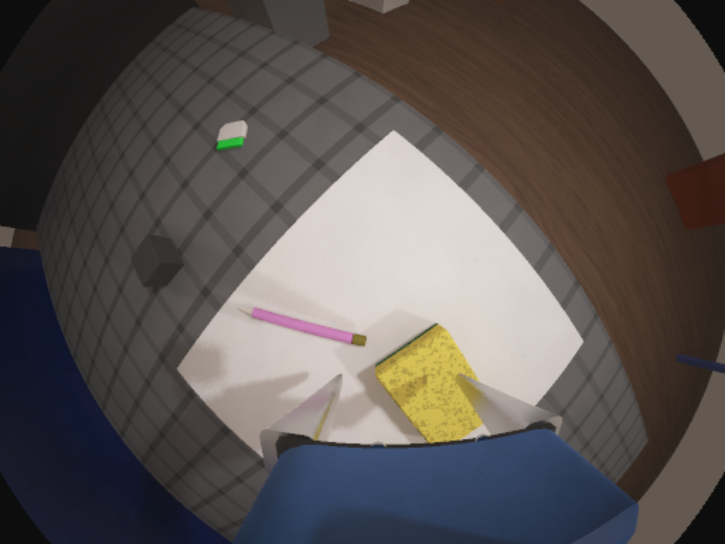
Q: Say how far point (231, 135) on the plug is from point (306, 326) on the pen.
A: ~200 millimeters
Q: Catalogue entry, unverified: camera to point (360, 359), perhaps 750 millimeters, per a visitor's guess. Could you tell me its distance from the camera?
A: ~207 millimeters
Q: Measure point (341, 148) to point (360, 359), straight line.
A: ~186 millimeters
